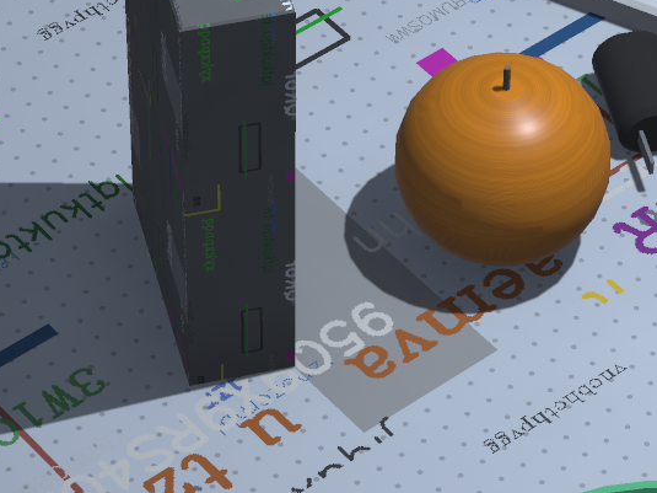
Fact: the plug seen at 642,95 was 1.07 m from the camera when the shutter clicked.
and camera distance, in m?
1.07
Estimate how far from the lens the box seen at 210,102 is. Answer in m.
0.95
